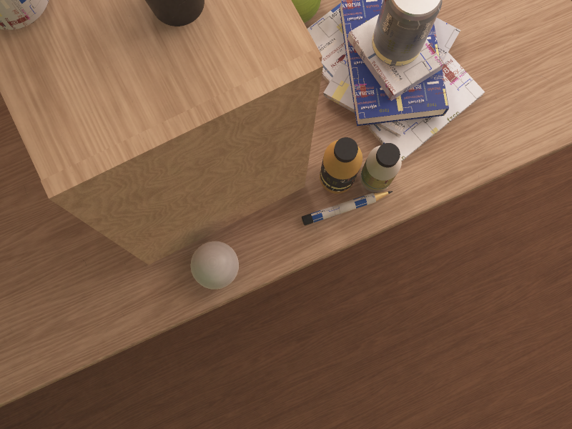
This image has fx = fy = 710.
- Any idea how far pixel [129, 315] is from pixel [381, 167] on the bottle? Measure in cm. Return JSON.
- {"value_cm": 41}
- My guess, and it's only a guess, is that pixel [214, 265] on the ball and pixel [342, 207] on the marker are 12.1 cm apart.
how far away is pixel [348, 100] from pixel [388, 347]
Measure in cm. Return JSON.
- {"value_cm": 86}
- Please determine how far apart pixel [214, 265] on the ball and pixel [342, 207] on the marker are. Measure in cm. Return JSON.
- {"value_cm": 20.6}
